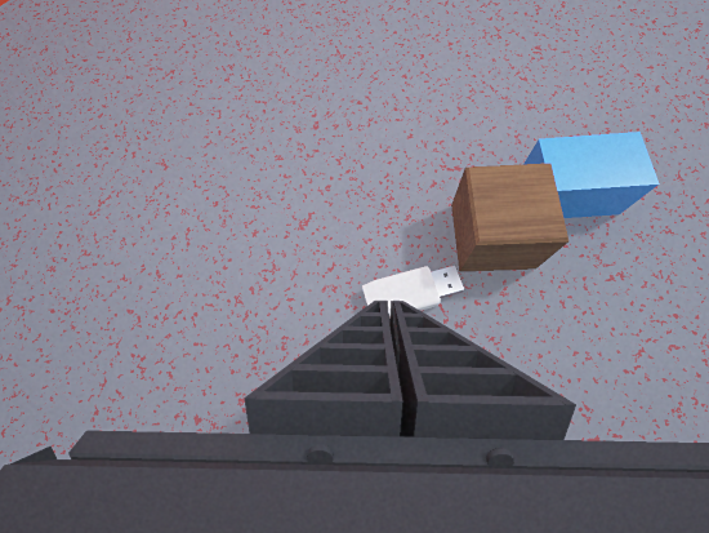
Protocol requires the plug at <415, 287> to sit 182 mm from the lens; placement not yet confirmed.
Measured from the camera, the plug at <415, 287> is 164 mm away.
